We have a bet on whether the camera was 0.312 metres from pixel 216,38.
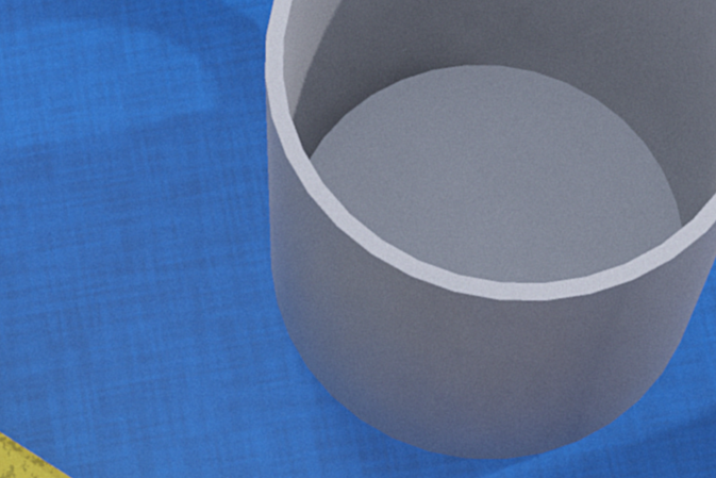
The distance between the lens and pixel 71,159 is 0.551 metres.
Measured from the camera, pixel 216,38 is 0.562 metres away.
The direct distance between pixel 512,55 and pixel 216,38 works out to 0.063 metres.
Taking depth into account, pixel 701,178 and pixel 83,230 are 0.127 metres apart.
